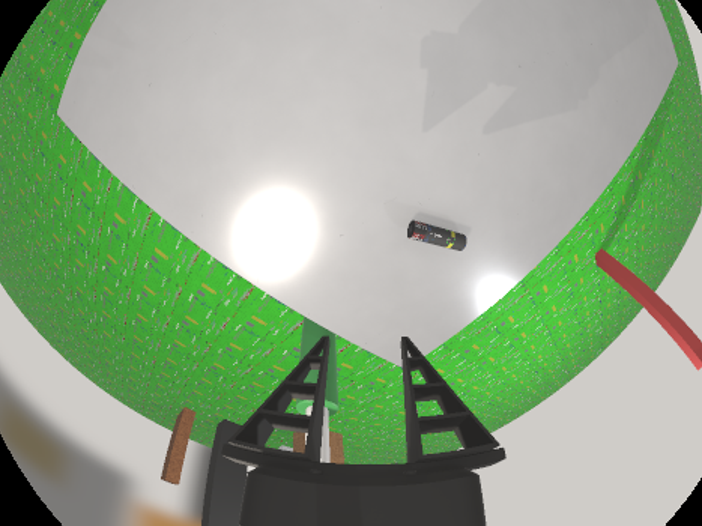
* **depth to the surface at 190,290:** 121.6 centimeters.
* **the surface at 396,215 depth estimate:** 27.1 centimeters.
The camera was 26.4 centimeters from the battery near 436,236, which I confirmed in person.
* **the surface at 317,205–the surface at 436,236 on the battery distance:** 13.3 centimeters.
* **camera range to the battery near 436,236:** 26.4 centimeters.
